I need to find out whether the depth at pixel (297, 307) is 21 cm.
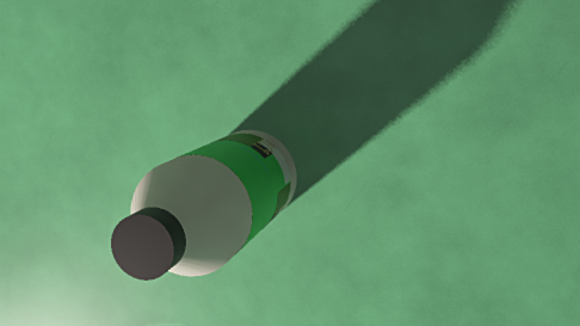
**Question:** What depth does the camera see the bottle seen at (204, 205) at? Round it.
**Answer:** around 32 cm

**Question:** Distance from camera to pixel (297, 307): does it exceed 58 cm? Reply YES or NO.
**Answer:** NO

